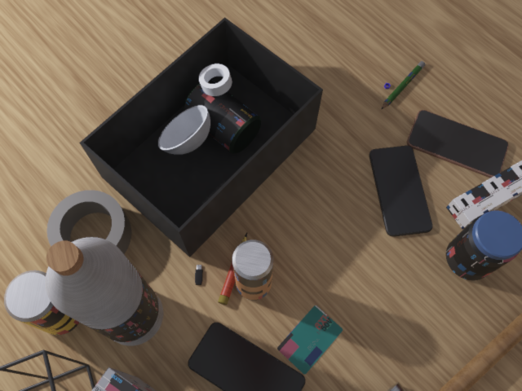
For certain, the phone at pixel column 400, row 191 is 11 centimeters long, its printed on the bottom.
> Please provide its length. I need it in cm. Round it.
11 centimeters.
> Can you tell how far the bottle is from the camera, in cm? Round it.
Around 41 centimeters.
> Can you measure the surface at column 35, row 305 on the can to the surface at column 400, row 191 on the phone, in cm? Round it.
Around 41 centimeters.
